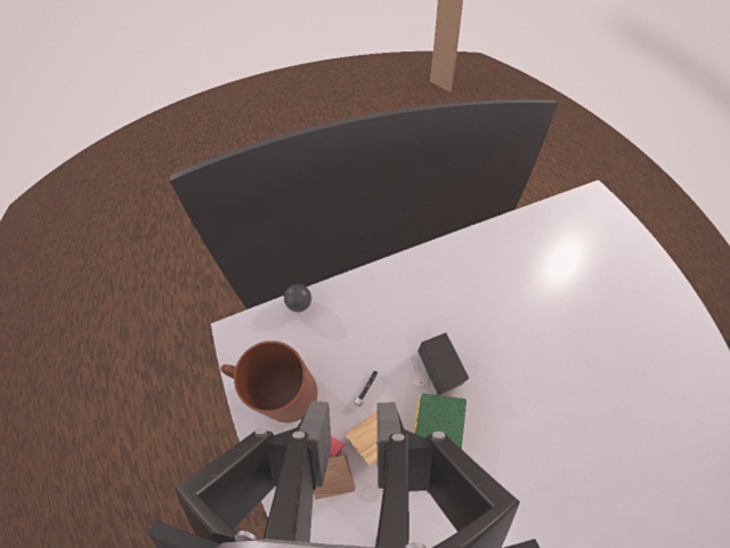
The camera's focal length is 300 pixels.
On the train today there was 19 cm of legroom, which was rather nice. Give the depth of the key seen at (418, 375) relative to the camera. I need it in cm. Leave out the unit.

39.7

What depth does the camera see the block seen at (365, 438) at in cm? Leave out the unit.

30.9

